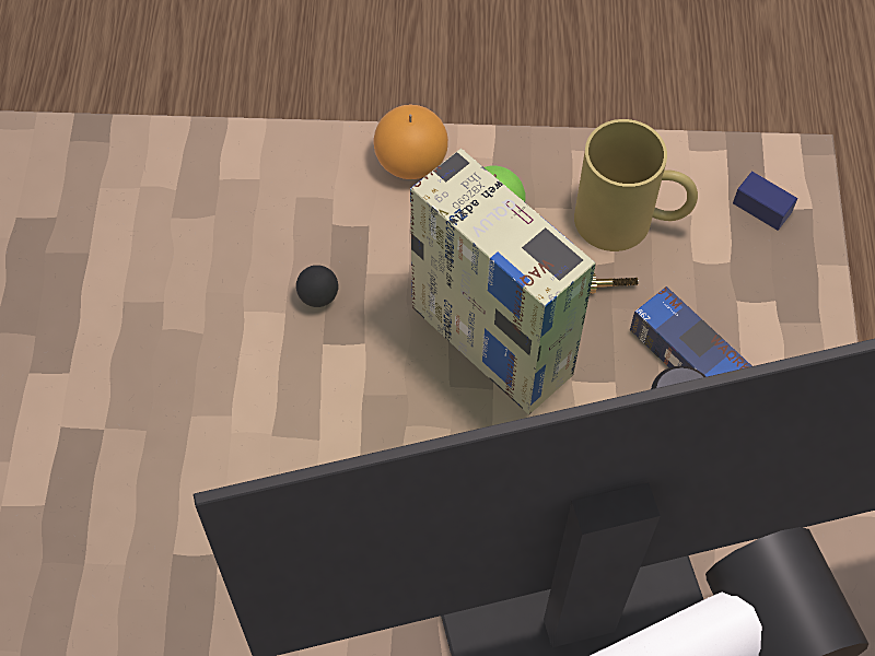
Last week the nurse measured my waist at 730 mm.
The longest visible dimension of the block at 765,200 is 55 mm.
